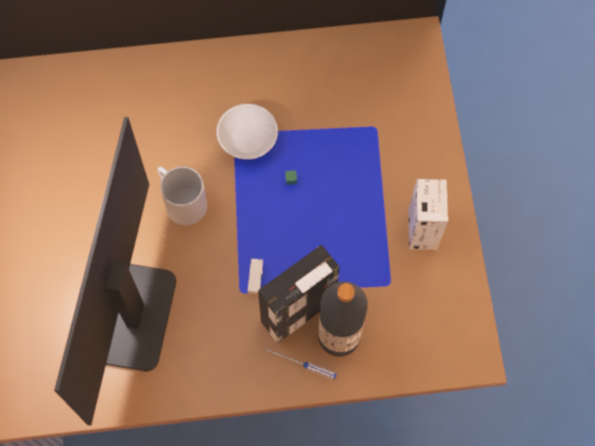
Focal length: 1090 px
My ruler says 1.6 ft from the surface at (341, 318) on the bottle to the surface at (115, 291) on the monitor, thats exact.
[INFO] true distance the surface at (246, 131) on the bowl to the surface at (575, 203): 4.9 ft
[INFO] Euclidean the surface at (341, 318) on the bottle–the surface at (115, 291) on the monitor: 1.6 ft
